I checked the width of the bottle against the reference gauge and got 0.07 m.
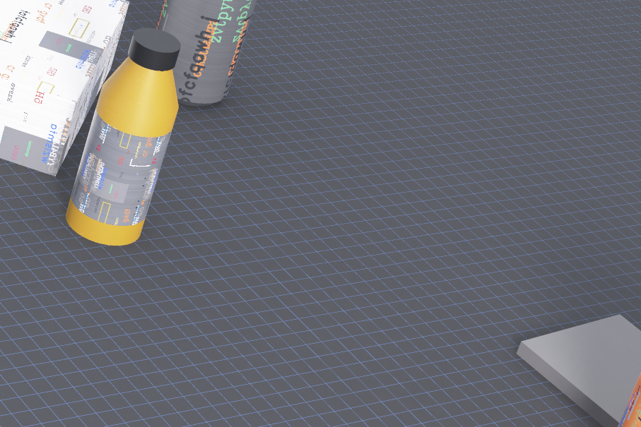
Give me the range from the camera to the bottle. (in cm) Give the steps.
Physical size ≈ 7.0 cm (given)
Edge pixels: (91, 125), (166, 147)
Apparent size = √((166 − 91)² + (147 − 125)²) = 78 px
Focal length ≈ 2480 px
Depth = focal length × physical size / apparent size = 2480 × 7.0 / 78 = 222.6 cm
